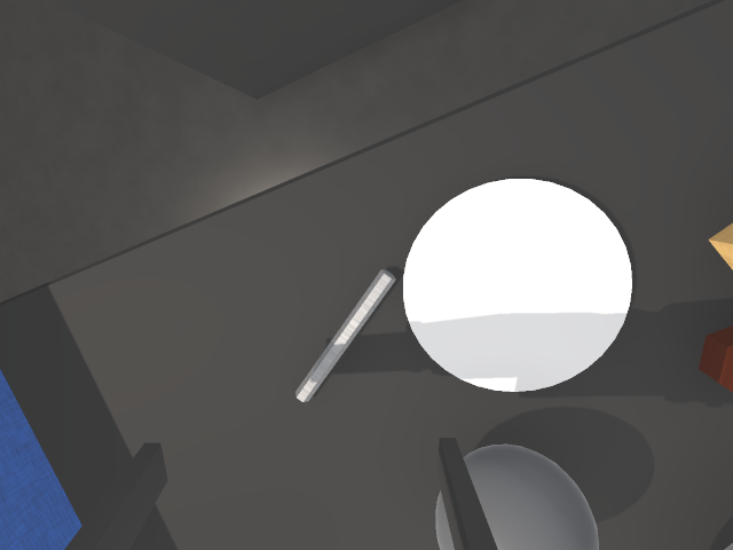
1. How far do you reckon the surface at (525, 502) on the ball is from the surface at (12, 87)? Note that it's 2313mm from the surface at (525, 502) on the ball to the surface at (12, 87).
In the real scene, the surface at (525, 502) on the ball and the surface at (12, 87) are separated by 2313mm, point to point.
